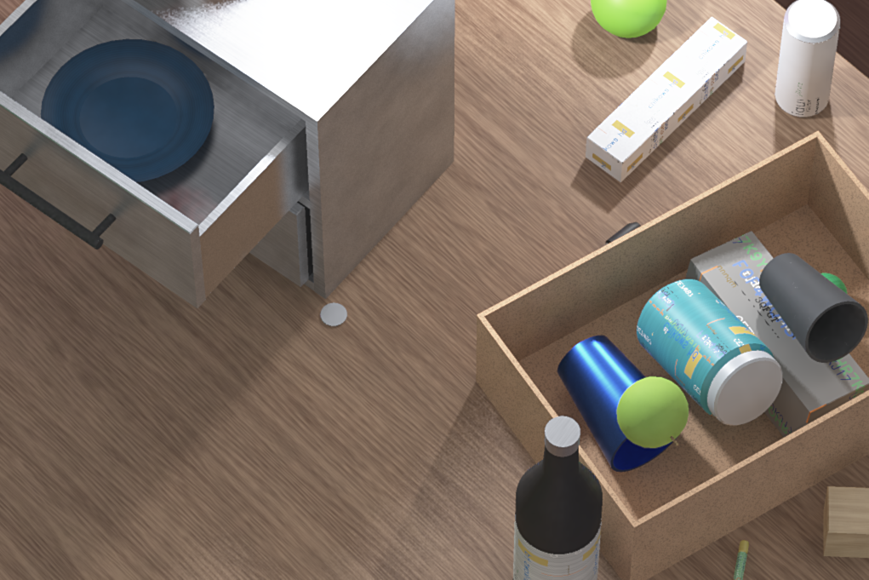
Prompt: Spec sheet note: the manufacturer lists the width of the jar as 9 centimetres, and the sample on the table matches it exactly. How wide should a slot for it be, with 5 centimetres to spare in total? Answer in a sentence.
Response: Going by the figure you gave, it's 14 centimetres.

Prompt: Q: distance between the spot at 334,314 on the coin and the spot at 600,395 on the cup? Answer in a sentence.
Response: The spot at 334,314 on the coin and the spot at 600,395 on the cup are 33 centimetres apart.

